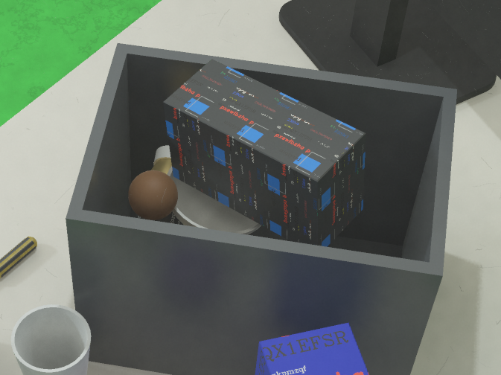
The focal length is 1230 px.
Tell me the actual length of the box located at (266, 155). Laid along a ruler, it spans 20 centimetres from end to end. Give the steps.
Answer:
True size ≈ 20.0 cm (from the question)
No estimate is needed, so the answer is 20.0 cm.
